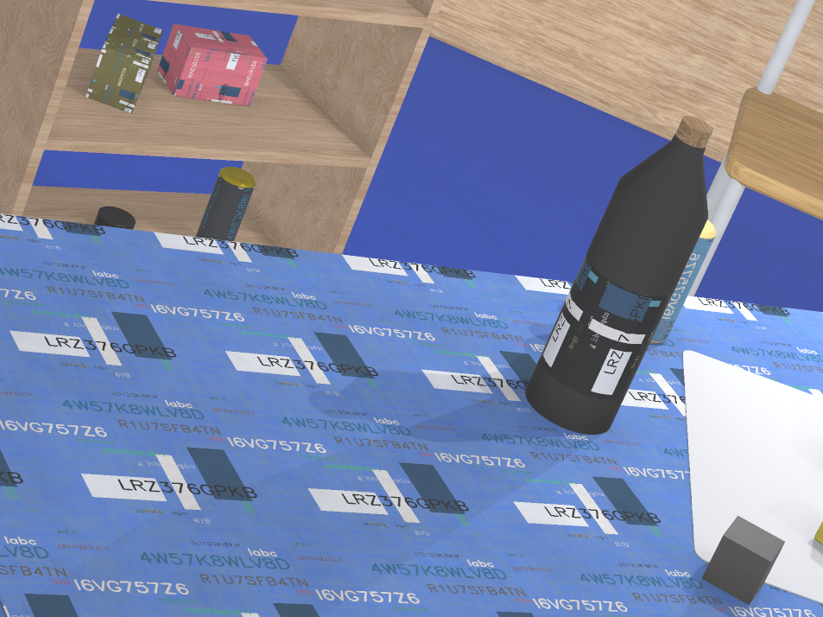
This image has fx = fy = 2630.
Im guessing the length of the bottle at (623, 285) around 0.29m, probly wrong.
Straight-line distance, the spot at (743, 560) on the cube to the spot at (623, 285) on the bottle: 0.28m.
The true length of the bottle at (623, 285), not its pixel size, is 0.32m.
